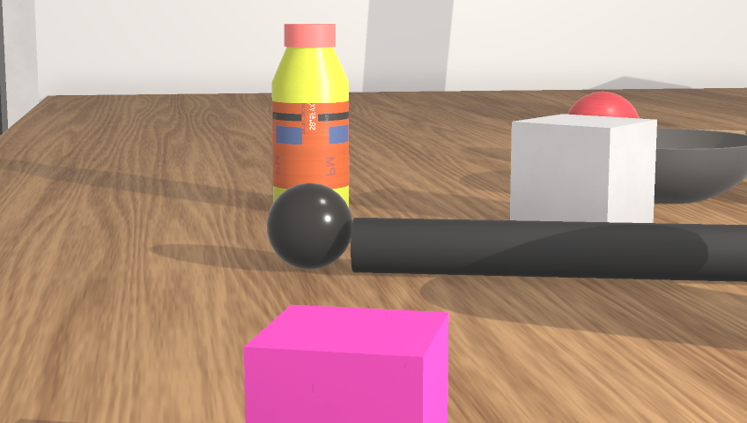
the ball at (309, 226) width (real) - 38 millimeters.
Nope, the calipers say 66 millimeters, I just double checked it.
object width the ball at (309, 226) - 66 millimeters.
